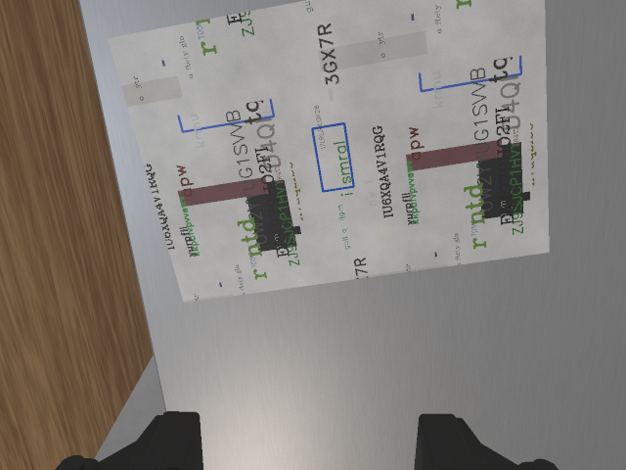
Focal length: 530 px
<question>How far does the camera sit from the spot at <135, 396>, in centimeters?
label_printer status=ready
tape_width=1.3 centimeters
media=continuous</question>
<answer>The spot at <135, 396> sits about 148.8 centimeters away.</answer>
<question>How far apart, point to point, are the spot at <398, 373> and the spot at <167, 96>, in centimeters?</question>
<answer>29.4 centimeters</answer>
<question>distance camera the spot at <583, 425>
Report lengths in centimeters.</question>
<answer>It's roughly 47 centimeters from the lens.</answer>
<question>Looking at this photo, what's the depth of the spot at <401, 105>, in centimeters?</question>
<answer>The depth is 37.8 centimeters.</answer>
